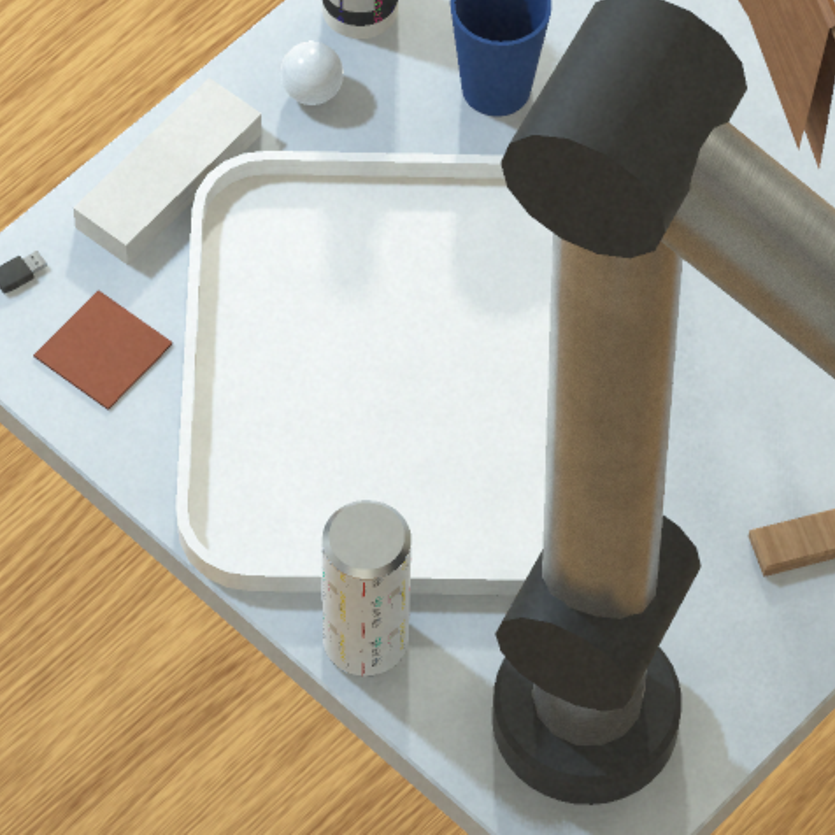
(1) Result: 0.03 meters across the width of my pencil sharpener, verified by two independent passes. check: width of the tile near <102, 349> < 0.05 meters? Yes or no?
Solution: No
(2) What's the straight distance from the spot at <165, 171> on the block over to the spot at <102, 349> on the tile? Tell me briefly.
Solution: Around 0.13 meters, point to point.
